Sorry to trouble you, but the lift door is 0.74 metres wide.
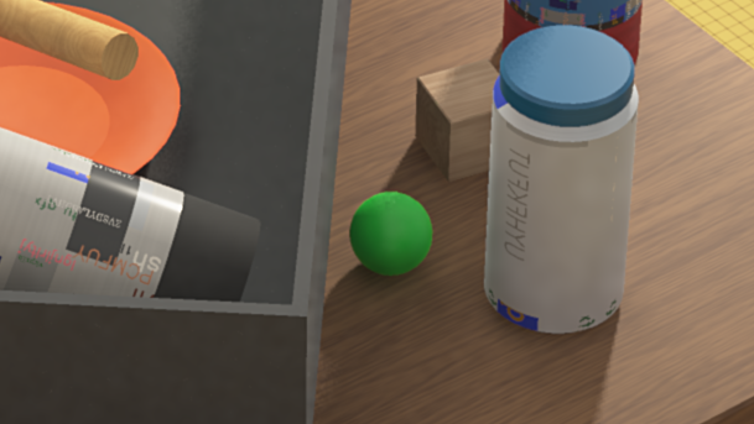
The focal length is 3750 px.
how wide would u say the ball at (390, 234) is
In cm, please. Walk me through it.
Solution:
Depth ≈ 191.7 cm
Opposite edges: (362, 204), (420, 263)
Size in the image = √((420 - 362)² + (263 - 204)²) = 83 px
Real size = depth · size in the image / focal length = 191.7 · 83 / 3750 = 4.2 cm
